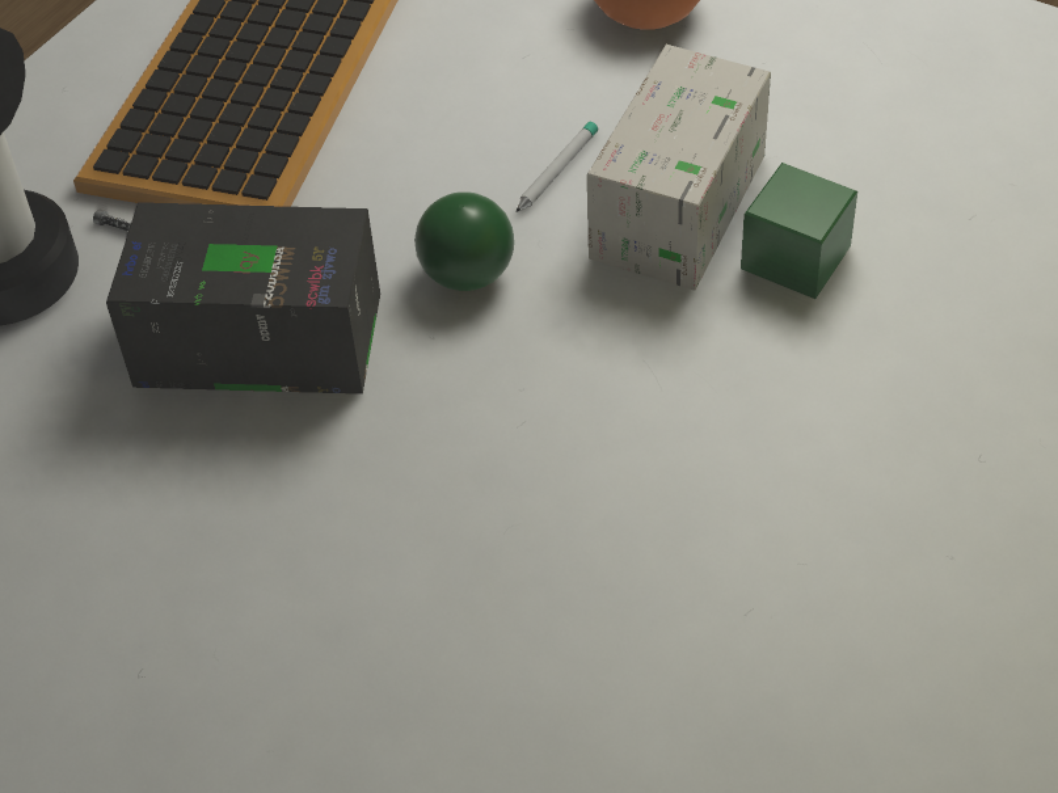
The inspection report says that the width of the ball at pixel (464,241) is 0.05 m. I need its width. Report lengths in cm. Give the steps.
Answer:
Real size = 5.0 cm (your figure)
Answer: 5.0 cm
